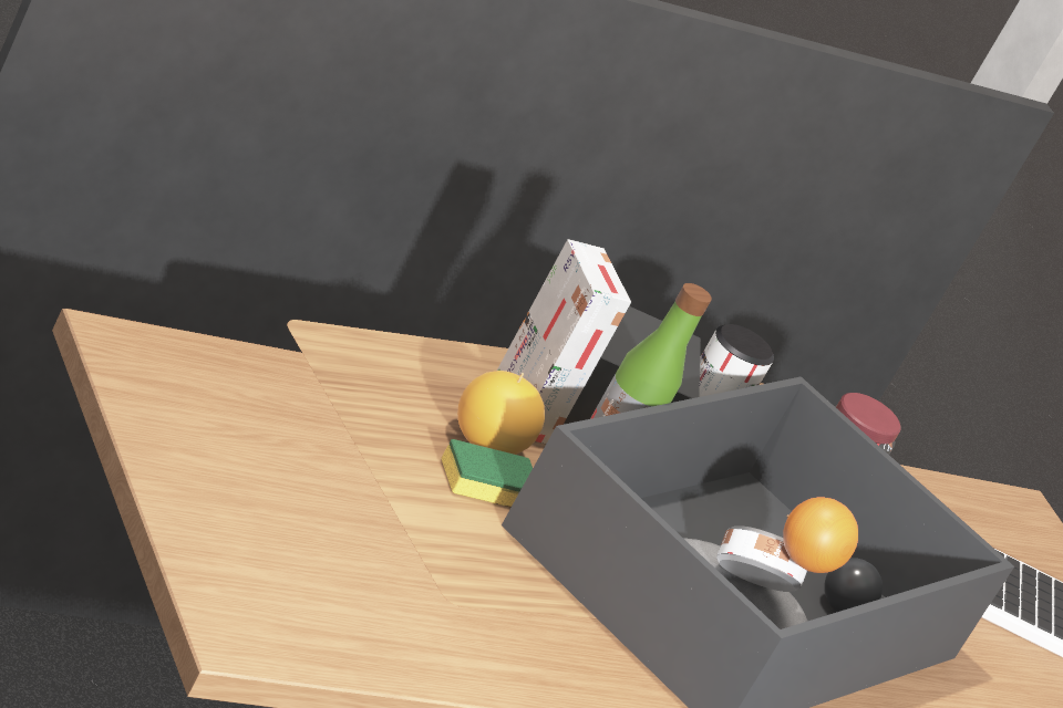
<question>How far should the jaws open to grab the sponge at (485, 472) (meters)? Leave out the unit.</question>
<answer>0.08</answer>
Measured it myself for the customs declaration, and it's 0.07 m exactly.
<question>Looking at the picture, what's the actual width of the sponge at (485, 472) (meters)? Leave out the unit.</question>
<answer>0.07</answer>
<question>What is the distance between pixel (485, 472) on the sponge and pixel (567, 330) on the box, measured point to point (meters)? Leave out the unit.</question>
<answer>0.16</answer>
